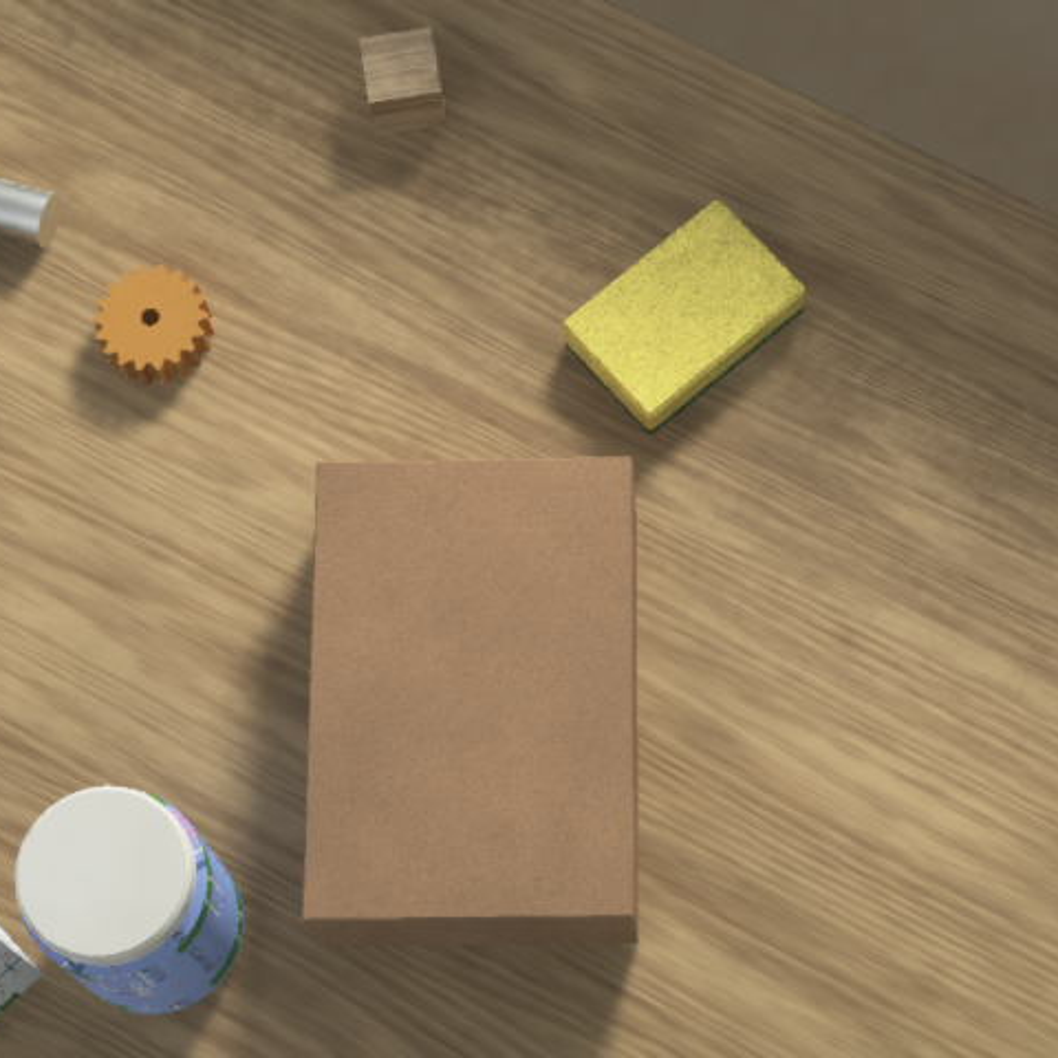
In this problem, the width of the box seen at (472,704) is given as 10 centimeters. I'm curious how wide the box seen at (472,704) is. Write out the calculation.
Actual size = 10.0 cm (from the question)
Answer: 10.0 cm
